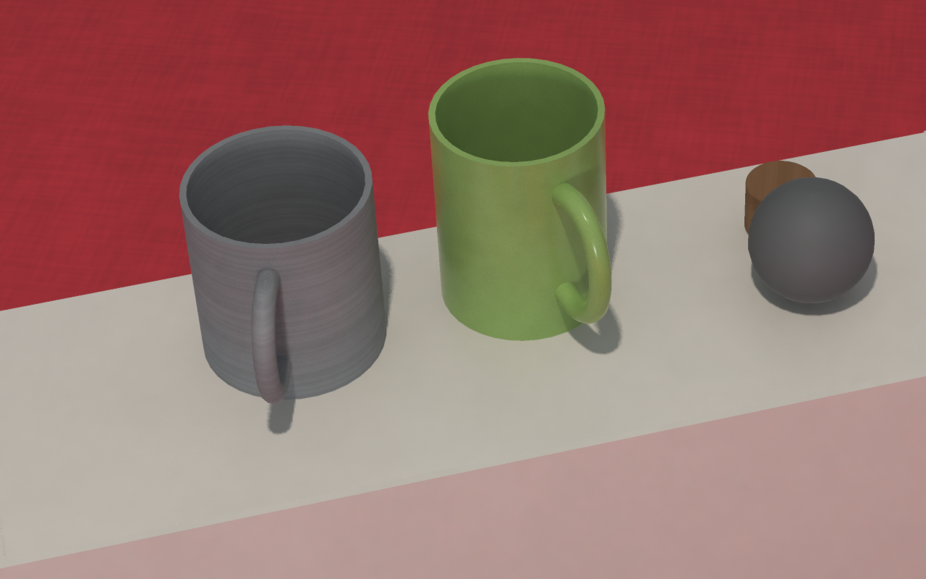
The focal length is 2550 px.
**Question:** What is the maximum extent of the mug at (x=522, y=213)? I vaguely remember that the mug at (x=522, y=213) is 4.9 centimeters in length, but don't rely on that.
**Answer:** Somewhere around 12.6 centimeters.

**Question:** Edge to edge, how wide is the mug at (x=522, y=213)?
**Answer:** I'd say 7.6 centimeters.

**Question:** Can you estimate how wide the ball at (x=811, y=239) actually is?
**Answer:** Around 5.6 centimeters, I'd say.

